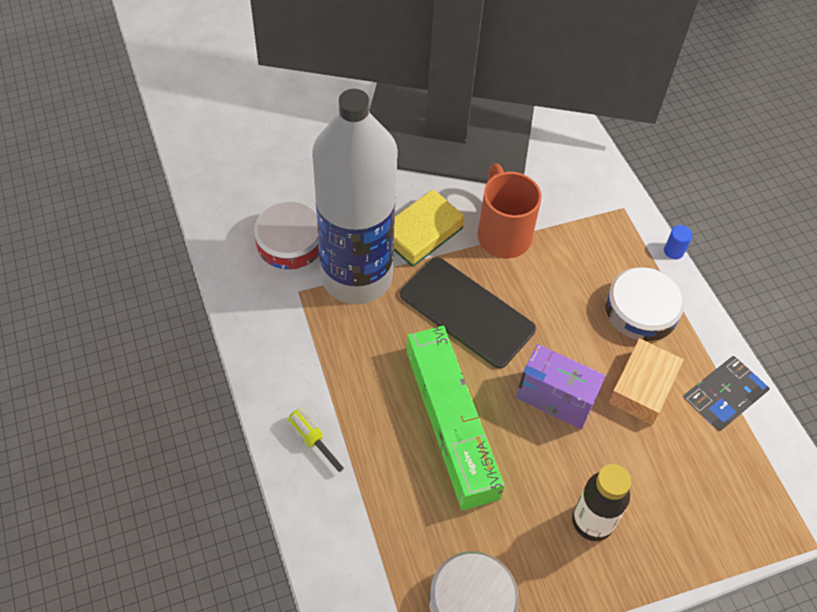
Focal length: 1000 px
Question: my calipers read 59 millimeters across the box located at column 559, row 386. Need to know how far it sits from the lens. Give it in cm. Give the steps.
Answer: Physical size = 5.9 cm, as given
Opposite edges: (523, 370), (592, 402)
Size in pixels = √((592 − 523)² + (402 − 370)²) = 76 px
Distance from the camera = focal length × physical size / size in pixels = 1000 × 5.9 / 76 = 77.6 cm
